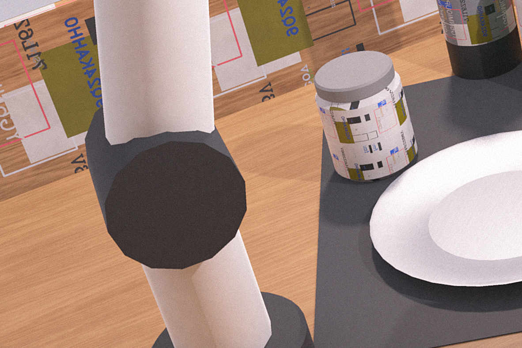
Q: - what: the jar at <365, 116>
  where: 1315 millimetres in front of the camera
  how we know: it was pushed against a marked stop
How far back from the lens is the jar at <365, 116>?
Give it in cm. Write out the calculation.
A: Distance from the camera ≈ 131.5 cm (given)
Answer: 131.5 cm
